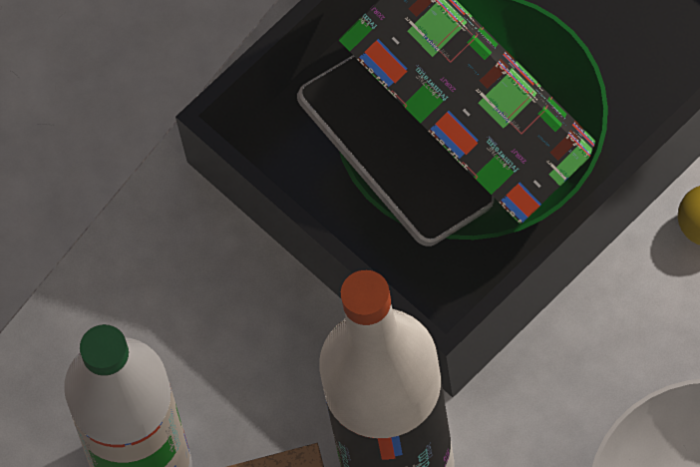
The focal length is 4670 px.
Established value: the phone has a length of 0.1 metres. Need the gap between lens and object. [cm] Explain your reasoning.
Physical size ≈ 10.0 cm (given)
Edge pixels: (316, 76), (462, 226)
Apparent size = √((462 − 316)² + (226 − 76)²) = 209 px
Depth = focal length × physical size / apparent size = 4670 × 10.0 / 209 = 223.4 cm
